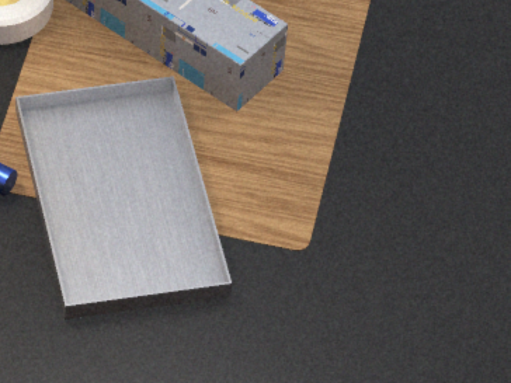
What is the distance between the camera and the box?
~3.19 m.
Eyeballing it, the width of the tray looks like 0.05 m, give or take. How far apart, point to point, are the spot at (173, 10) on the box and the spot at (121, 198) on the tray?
~0.2 m.
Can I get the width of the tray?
~0.16 m.
